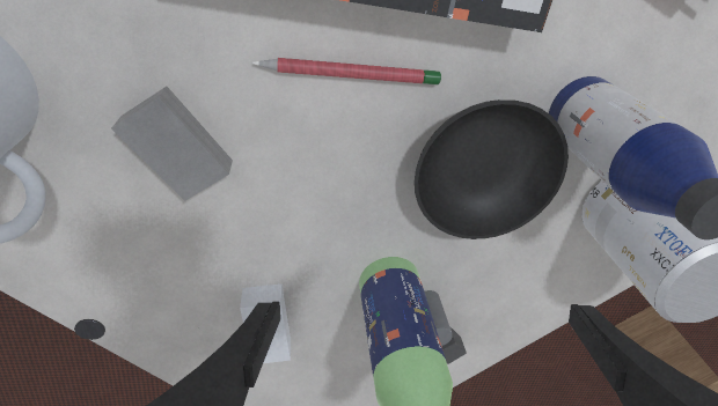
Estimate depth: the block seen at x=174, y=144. 31.4 cm
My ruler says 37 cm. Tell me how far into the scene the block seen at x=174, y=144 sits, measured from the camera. 37 cm
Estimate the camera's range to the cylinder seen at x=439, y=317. 48.1 cm
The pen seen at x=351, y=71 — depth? 36.6 cm
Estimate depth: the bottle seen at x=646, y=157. 30.3 cm
